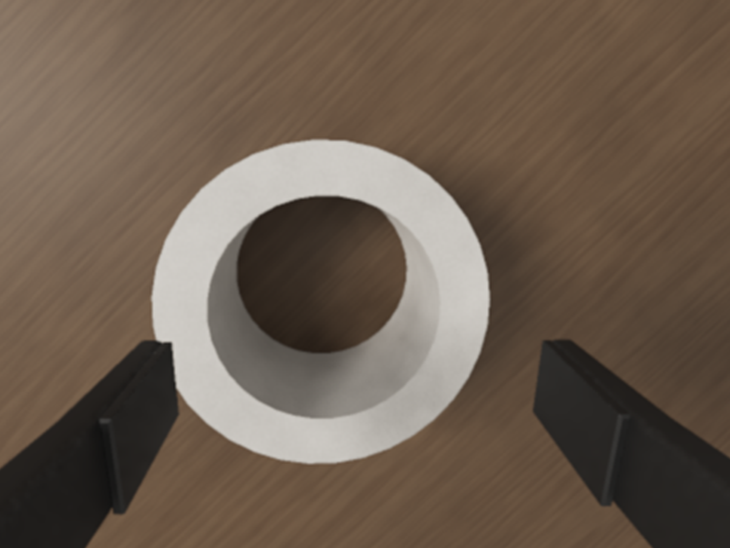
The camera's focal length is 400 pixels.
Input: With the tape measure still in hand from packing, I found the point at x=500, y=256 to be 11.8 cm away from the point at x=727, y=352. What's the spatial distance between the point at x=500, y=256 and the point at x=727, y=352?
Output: 11.8 cm.
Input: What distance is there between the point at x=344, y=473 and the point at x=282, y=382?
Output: 6.9 cm.
